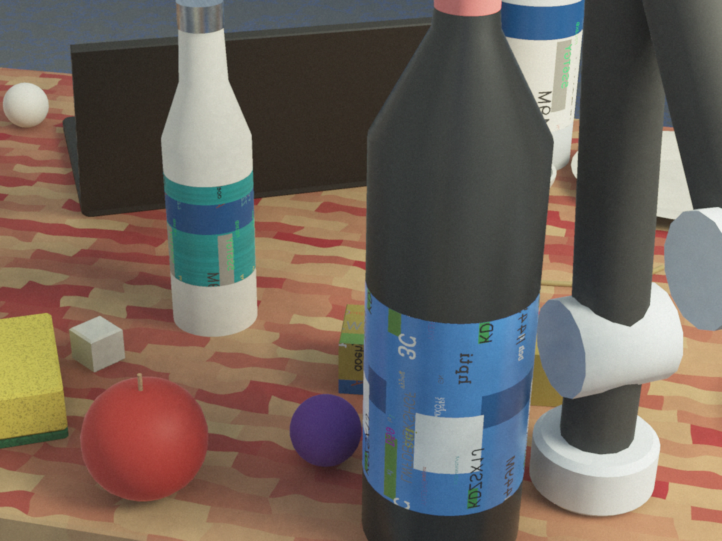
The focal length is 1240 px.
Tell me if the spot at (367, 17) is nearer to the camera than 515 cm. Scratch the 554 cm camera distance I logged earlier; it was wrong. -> yes
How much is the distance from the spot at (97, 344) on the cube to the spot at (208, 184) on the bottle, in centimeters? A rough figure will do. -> 13 cm
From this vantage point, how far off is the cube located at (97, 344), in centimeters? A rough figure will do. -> 82 cm
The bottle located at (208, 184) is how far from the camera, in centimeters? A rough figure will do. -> 81 cm
